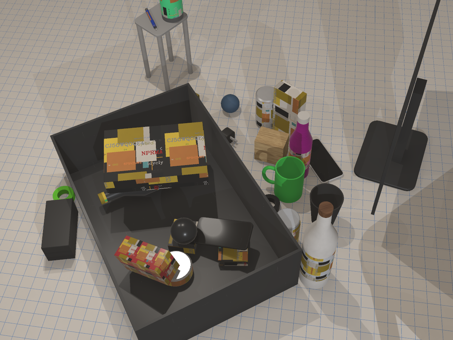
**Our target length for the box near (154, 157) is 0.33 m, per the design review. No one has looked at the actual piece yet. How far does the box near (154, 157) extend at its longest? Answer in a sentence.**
My estimate is 0.26 m.

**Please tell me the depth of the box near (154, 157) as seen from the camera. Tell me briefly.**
Close to 1.48 m.

